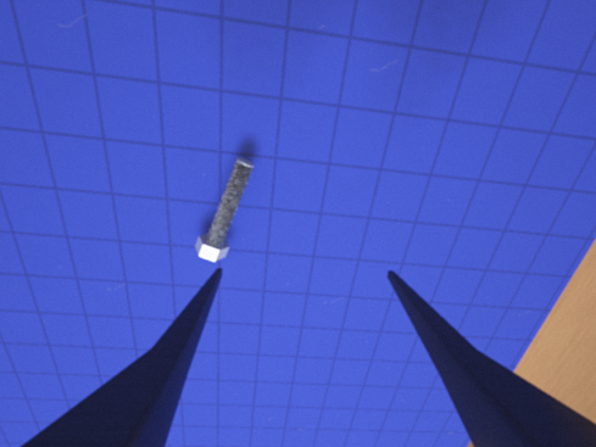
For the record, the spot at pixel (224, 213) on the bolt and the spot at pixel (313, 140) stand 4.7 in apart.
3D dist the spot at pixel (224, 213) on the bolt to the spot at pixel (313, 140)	4.7 in
